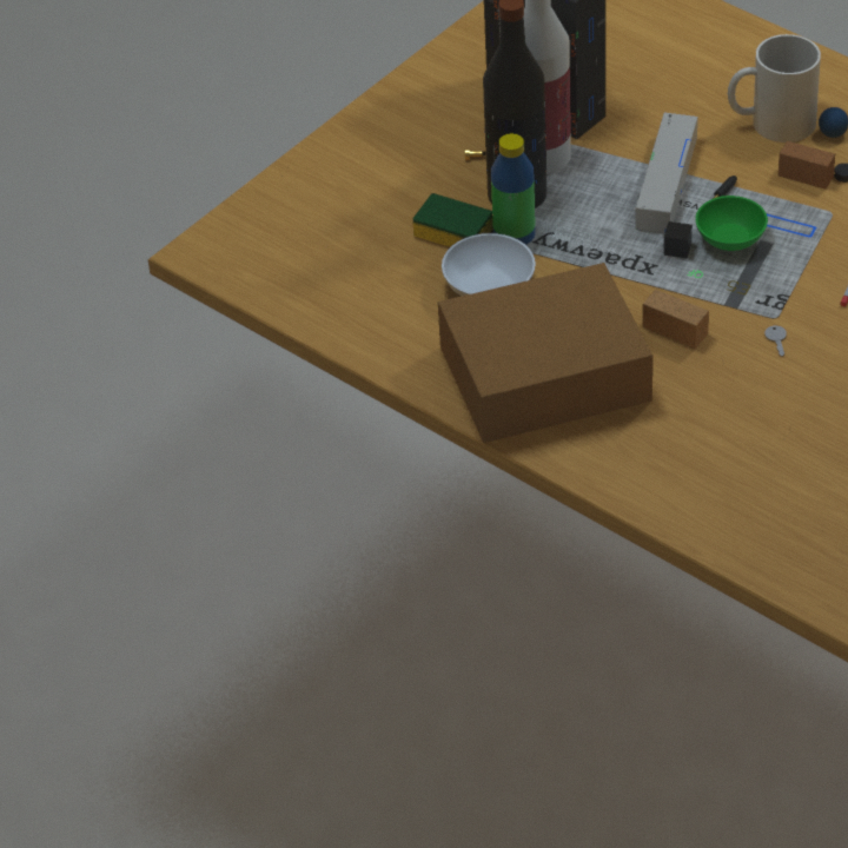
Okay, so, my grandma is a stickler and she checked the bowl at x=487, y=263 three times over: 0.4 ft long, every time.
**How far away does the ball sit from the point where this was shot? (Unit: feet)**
13.6 ft

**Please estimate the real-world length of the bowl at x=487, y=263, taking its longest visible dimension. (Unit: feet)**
0.4 ft

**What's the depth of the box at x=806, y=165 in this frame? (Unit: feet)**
13.4 ft

